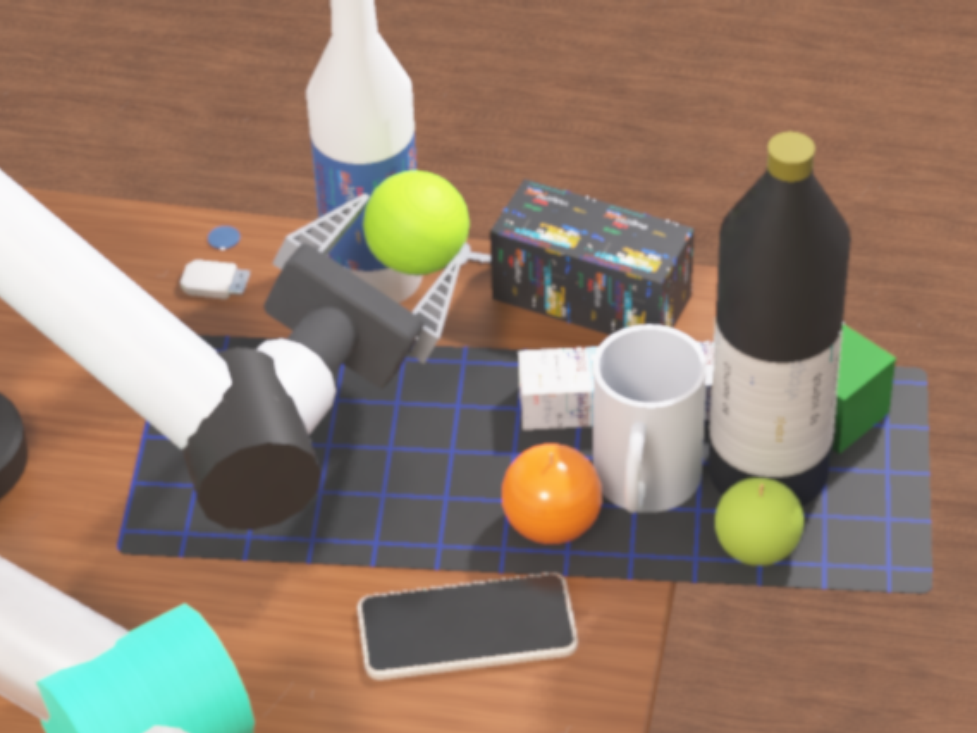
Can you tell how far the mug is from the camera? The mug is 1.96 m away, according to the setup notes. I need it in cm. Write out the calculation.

Distance = 196.0 cm (given)
No estimate is needed, so the answer is 196.0 cm.
